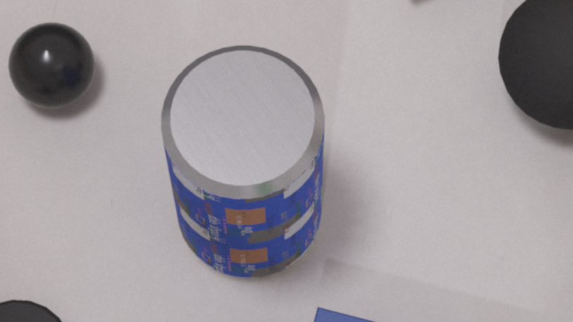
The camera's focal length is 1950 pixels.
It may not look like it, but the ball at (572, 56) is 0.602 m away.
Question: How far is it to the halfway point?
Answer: 0.301 m

